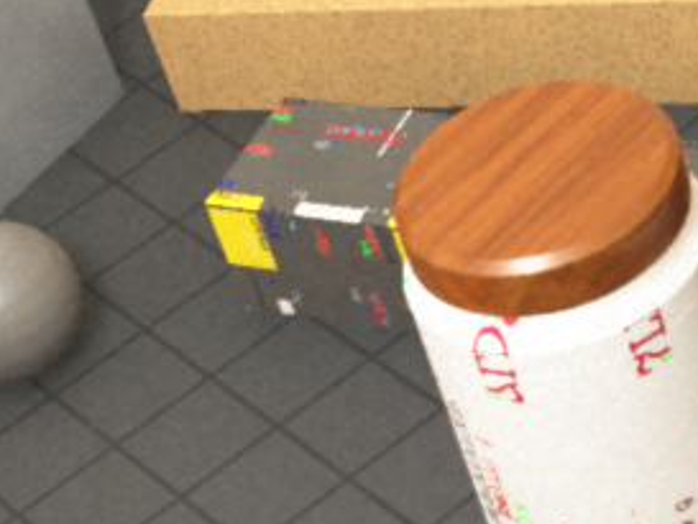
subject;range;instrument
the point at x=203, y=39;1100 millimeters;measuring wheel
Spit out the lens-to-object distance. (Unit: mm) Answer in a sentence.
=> The range from the camera to the point at x=203, y=39 is 1100 millimeters.
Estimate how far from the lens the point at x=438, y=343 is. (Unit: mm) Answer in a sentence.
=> In camera coordinates, the point at x=438, y=343 has a depth of 772 millimeters.
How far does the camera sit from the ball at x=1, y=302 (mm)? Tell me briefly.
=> The scene depth at the ball at x=1, y=302 is 1008 millimeters.
